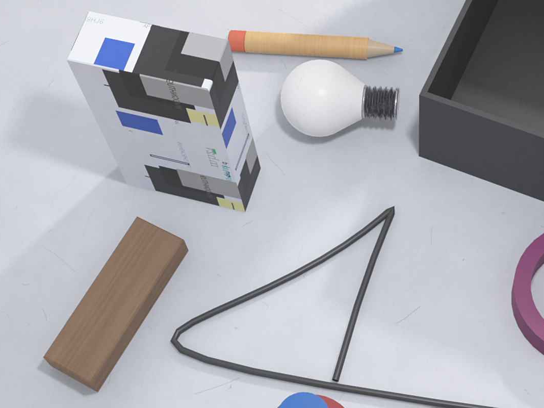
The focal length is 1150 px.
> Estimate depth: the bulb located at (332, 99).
Approximately 0.84 m.
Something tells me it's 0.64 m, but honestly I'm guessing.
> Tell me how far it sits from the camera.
Approximately 0.84 m.
